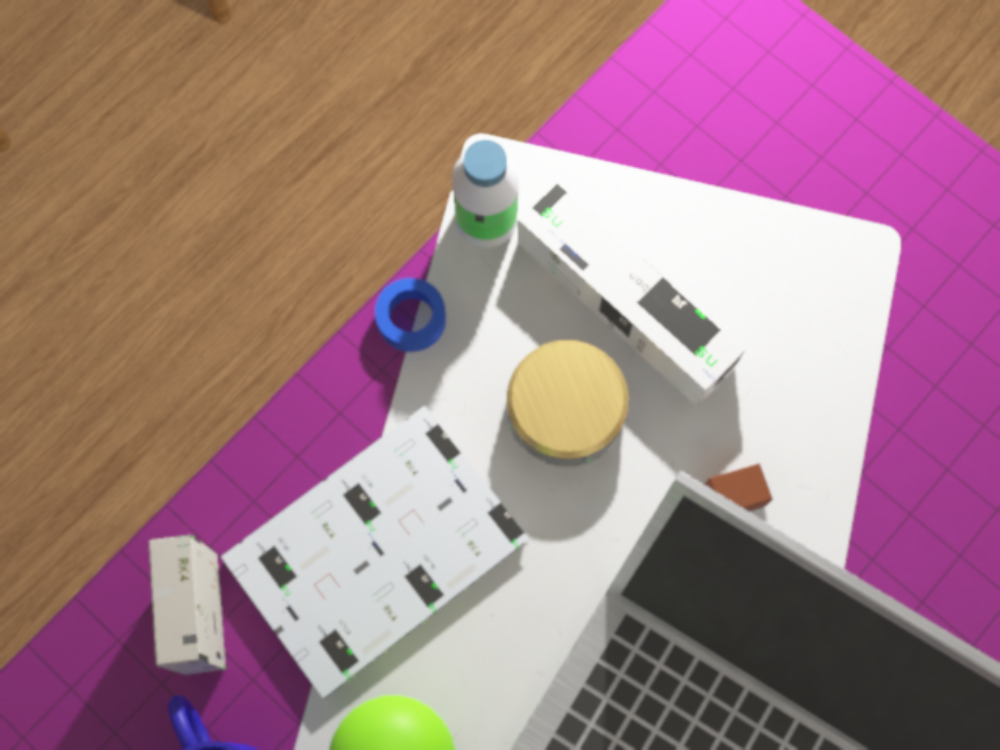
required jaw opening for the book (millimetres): 120
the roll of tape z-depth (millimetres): 966
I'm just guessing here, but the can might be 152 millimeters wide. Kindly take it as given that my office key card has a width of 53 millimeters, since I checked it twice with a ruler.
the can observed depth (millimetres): 920
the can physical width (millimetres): 83
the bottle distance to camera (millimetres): 915
